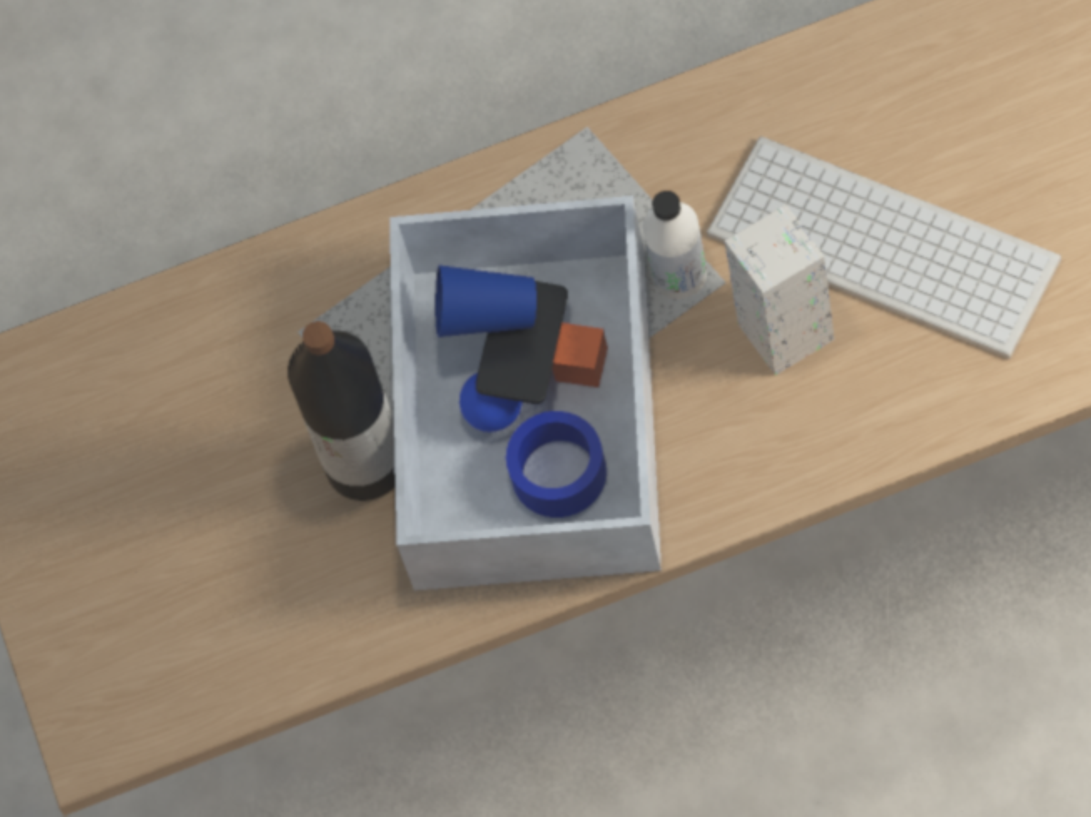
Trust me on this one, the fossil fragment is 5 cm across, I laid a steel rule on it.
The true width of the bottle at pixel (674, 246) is 6 cm.
